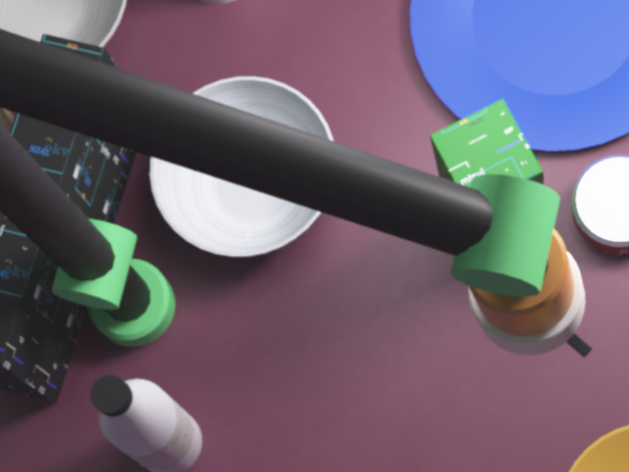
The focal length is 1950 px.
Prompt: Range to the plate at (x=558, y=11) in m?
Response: 1.8 m

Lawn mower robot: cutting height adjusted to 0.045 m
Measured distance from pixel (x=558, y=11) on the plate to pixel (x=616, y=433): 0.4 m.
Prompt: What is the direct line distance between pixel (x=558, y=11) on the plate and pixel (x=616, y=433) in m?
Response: 0.4 m

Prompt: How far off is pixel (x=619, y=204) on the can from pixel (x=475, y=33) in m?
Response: 0.22 m

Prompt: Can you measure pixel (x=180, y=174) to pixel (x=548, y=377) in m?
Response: 0.38 m

